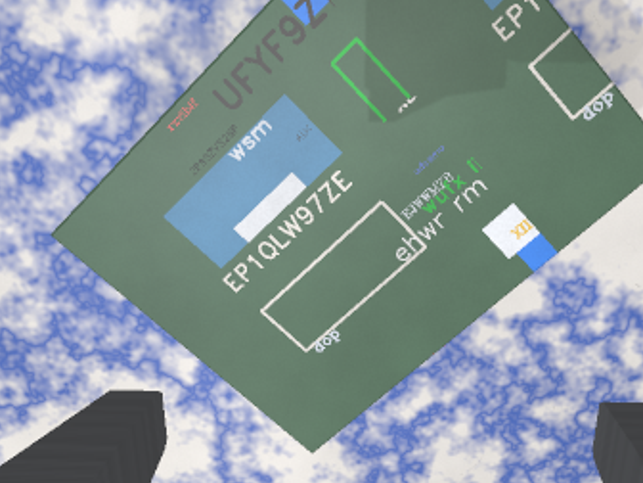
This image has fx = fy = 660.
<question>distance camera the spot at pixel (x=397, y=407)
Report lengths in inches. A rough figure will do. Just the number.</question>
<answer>12</answer>
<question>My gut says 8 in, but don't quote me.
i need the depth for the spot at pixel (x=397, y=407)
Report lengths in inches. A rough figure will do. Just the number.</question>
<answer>12</answer>
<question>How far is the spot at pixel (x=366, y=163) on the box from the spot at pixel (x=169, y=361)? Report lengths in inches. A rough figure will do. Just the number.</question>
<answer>6</answer>
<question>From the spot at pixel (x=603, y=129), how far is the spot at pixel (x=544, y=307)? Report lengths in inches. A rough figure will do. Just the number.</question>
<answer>5</answer>
